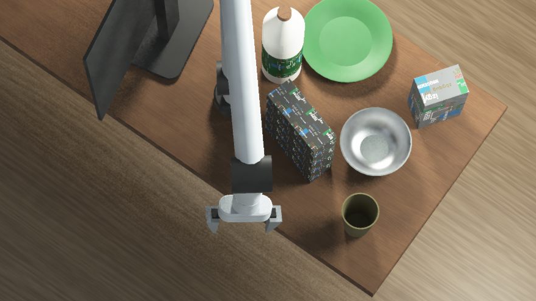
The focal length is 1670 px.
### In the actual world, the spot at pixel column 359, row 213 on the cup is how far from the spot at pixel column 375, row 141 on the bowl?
They're about 17 centimeters apart.

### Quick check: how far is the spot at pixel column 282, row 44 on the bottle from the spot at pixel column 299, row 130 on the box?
Just about 19 centimeters.

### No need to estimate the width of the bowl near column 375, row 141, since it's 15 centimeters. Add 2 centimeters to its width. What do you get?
It works out to 17 centimeters.

